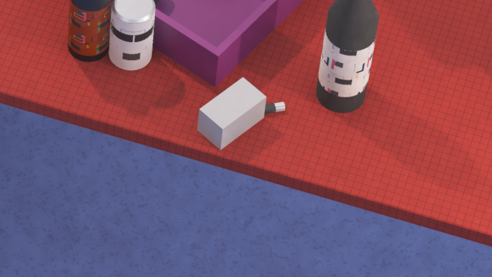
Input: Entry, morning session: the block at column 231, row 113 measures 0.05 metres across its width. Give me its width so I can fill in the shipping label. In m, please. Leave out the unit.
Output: 0.05
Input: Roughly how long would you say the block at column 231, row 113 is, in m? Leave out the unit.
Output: 0.08
